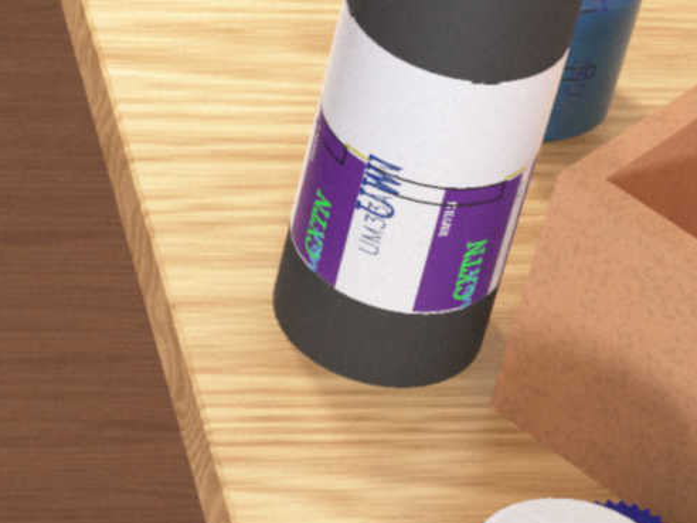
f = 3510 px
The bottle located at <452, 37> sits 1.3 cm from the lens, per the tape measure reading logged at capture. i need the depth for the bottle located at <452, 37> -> That 1.3 cm doesn't fit this picture. I'd estimate 1.29m.
